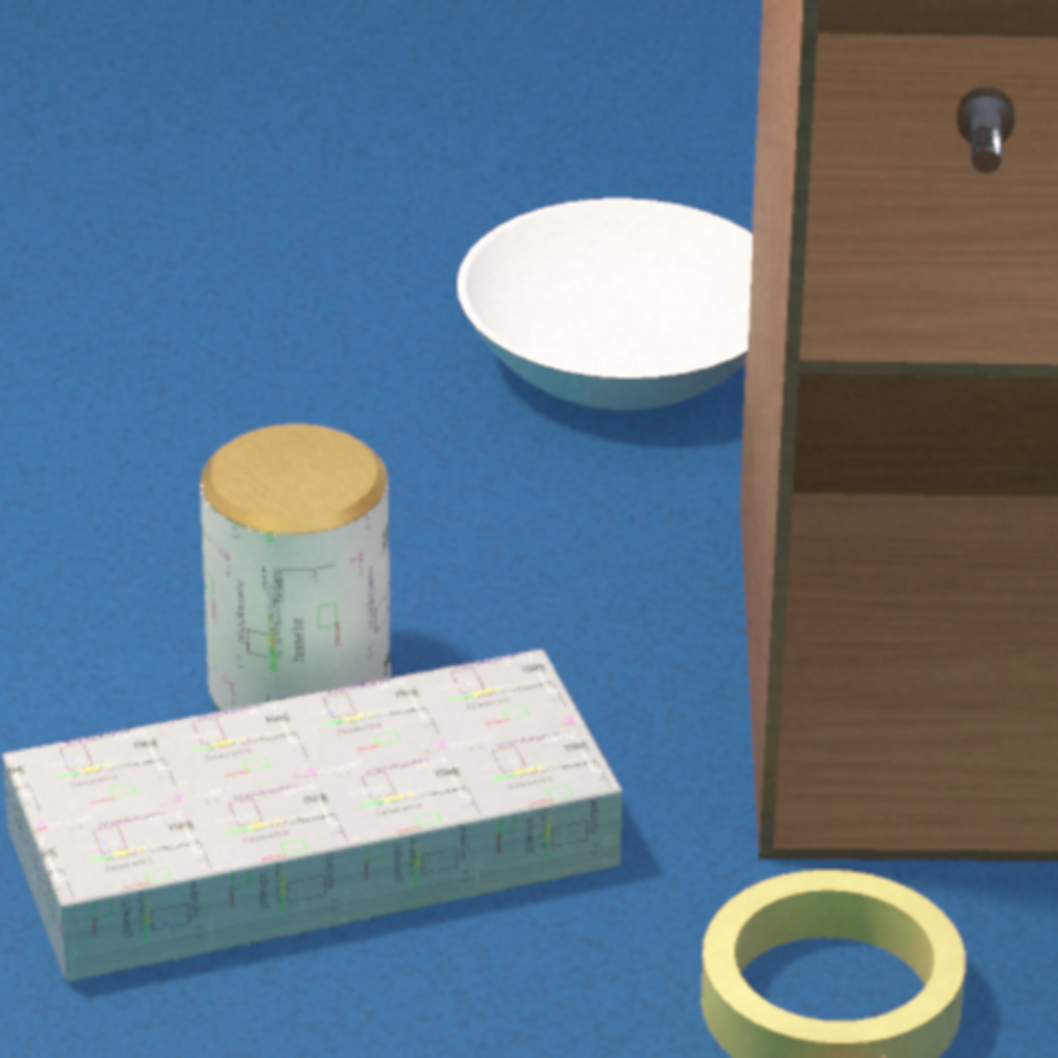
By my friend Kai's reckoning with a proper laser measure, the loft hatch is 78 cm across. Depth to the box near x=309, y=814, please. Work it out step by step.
Physical size ≈ 22.6 cm
Opposite edges: (26, 870), (597, 749)
Size in pixels = √((597 − 26)² + (870 − 749)²) = 584 px
Focal length ≈ 4460 px
Distance from the camera = focal length × physical size / size in pixels = 4460 × 22.6 / 584 = 172.6 cm
